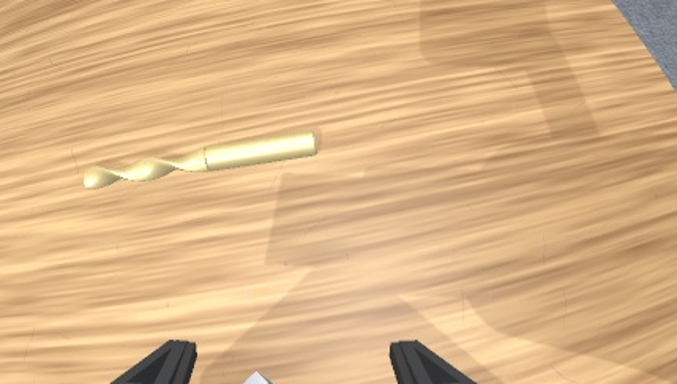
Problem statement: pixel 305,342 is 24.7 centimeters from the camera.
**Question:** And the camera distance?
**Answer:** 24.7 centimeters.

